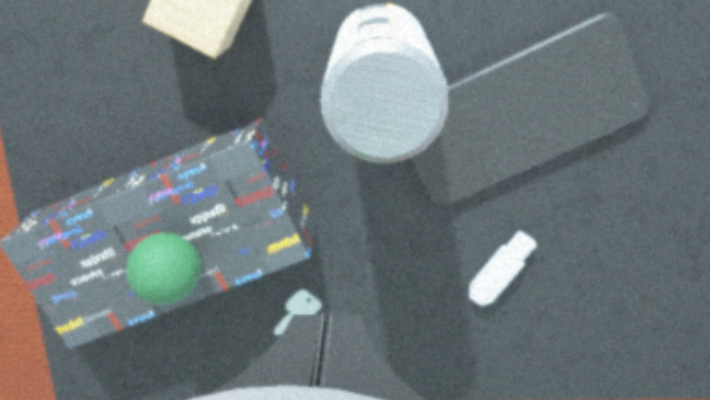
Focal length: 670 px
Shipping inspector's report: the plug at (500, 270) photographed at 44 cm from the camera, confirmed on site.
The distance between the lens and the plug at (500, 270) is 44 cm.
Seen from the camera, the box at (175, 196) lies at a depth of 39 cm.
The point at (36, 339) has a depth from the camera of 153 cm.
